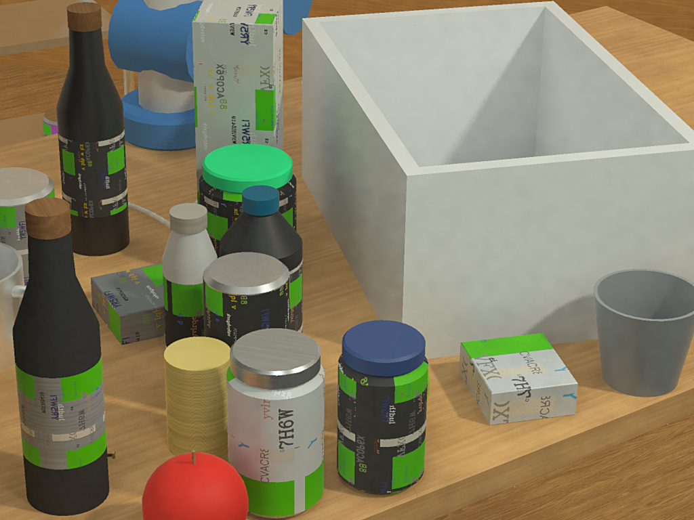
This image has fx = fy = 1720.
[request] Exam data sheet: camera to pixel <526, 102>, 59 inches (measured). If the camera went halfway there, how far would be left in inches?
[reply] Going by the figure you gave, it's 29.5 inches.
